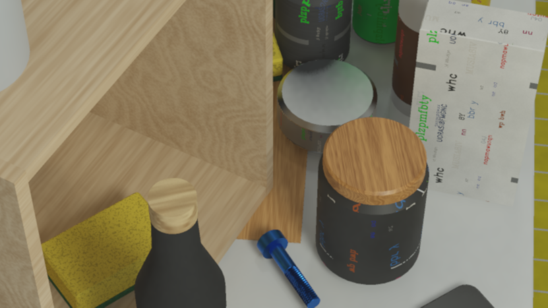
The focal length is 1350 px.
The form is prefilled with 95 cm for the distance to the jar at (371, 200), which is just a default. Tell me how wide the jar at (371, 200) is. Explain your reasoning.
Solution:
Distance from the camera ~ 100.2 cm
Endpoints: (317, 199), (425, 203)
Apparent span = sqrt((425 - 317)**2 + (203 - 199)**2) = 108 px
Actual span = distance from the camera * apparent span / focal length = 100.2 * 108 / 1350 = 8.0 cm
